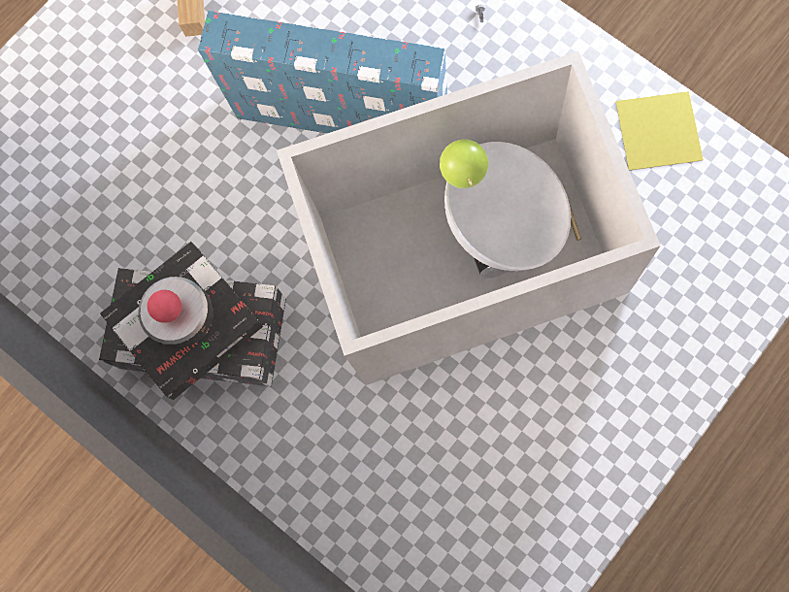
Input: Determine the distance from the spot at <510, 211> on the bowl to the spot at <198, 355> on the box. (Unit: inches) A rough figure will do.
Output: It comes to 18 in.
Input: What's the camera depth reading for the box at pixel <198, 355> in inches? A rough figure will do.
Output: About 45 in.
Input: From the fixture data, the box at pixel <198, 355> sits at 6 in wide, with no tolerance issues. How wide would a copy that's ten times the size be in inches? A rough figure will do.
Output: That comes to 60 in.
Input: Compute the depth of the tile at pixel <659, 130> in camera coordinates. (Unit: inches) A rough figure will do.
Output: Depth: 55 in.
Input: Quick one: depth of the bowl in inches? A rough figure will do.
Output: It's 51 in away.
